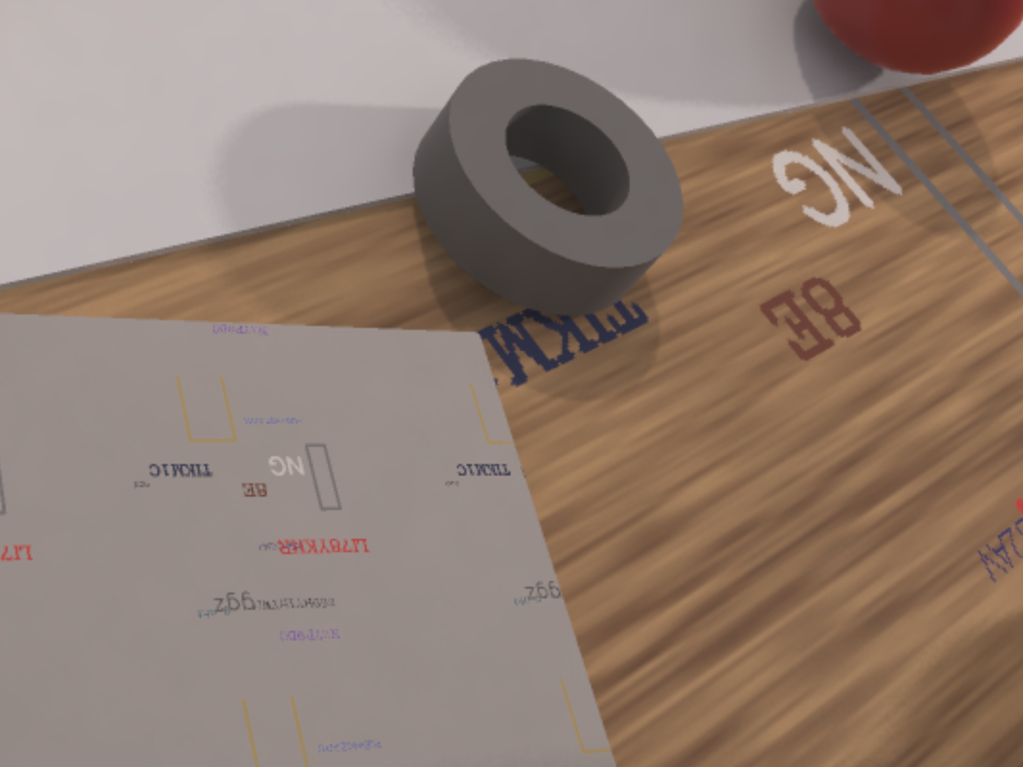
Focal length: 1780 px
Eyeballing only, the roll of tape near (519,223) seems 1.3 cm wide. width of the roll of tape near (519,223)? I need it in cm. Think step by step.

Distance ~ 39.5 cm
Opposite edges: (445, 104), (646, 271)
Span in pixels = sqrt((646 - 445)**2 + (271 - 104)**2) = 261 px
Real span = distance * span in pixels / focal length = 39.5 * 261 / 1780 = 5.8 cm
